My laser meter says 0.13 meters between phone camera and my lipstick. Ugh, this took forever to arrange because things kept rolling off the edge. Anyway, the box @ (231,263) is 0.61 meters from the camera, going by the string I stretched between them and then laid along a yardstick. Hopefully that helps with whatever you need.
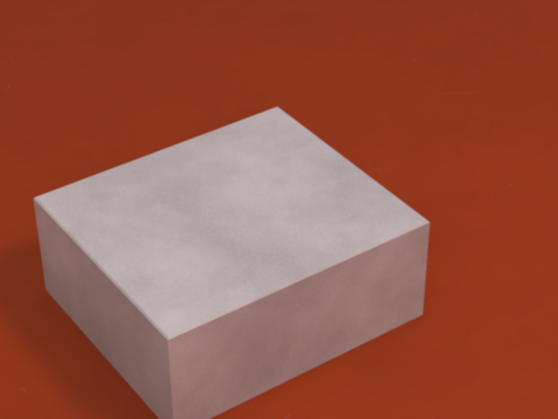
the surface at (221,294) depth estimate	0.59 meters
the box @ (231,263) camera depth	0.61 meters
